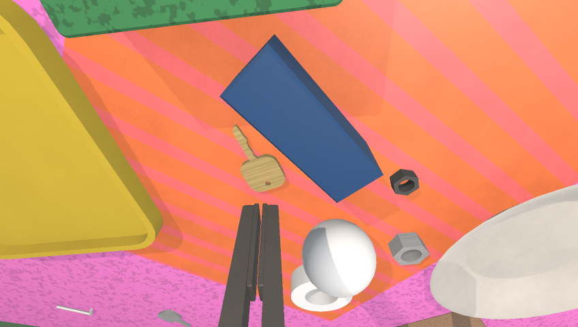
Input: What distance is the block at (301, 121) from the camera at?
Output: approximately 10.3 centimetres
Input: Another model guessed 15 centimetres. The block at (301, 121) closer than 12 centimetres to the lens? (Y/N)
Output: Y
